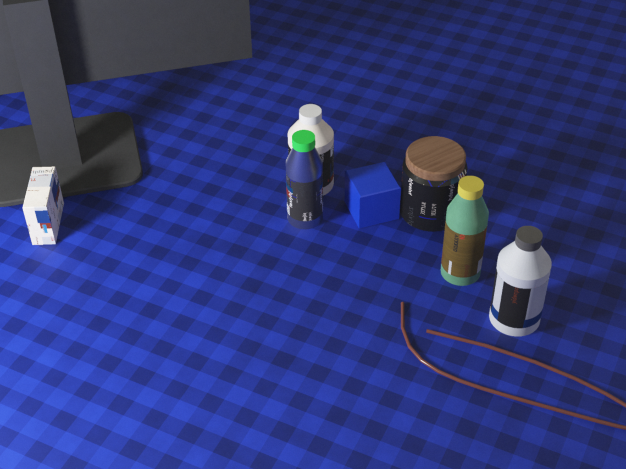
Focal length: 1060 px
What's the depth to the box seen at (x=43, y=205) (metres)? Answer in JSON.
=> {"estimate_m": 1.37}
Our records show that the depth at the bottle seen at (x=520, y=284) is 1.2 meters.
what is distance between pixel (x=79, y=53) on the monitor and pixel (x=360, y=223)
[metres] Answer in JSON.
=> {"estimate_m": 0.43}
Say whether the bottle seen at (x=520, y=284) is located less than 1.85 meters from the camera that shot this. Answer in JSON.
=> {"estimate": true}
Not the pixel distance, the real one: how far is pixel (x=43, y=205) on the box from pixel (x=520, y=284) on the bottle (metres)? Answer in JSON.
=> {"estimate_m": 0.6}
